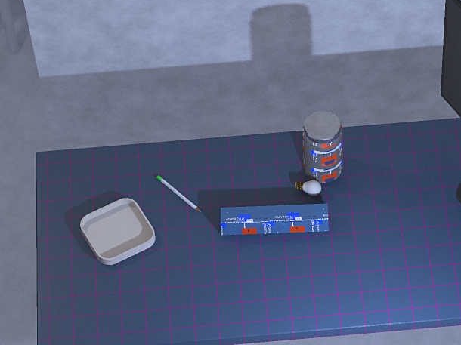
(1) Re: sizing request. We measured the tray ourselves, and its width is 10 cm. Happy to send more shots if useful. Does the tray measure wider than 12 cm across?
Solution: No.
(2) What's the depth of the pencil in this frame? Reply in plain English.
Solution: That's 319 cm.
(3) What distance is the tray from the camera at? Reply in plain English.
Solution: The depth is 315 cm.
